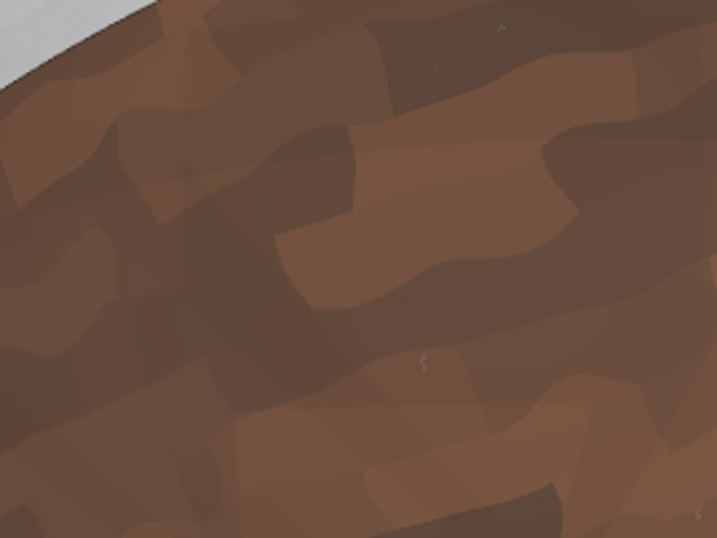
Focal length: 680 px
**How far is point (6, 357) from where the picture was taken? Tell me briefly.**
Its depth is about 0.171 meters.

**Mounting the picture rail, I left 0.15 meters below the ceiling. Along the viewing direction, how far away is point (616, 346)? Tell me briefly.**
I'd say 0.153 meters.

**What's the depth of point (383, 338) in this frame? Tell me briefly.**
Close to 0.159 meters.

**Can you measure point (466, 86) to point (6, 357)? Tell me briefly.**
It's about 0.138 meters.

